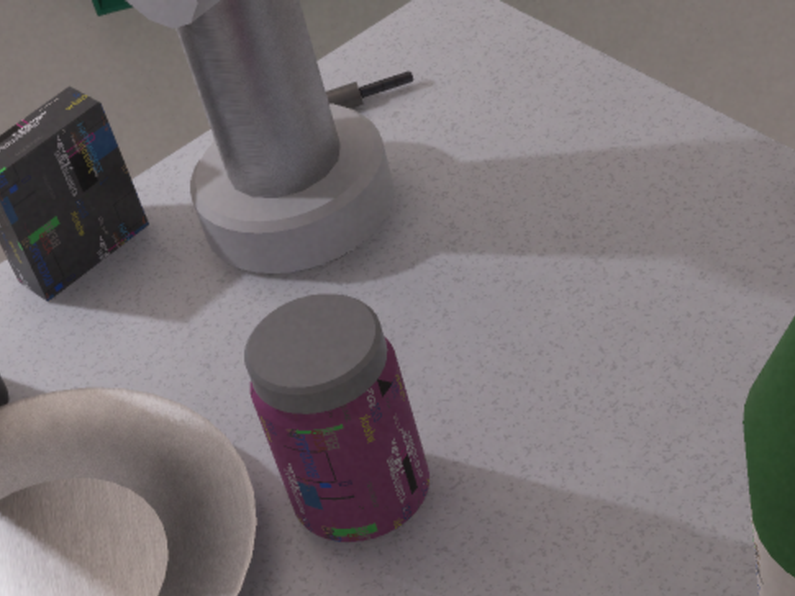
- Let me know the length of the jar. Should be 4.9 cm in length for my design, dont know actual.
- 10.5 cm
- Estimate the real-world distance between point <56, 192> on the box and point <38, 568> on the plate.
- 20.8 cm
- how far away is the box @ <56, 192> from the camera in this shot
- 87 cm
